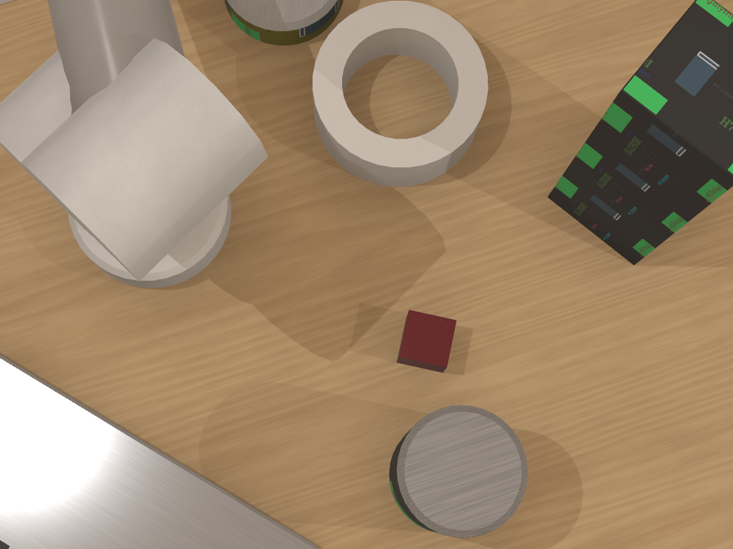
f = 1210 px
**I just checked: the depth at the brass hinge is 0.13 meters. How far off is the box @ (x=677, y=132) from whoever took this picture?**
0.607 meters

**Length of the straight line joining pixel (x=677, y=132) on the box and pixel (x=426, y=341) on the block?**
0.232 meters

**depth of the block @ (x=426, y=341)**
0.771 meters

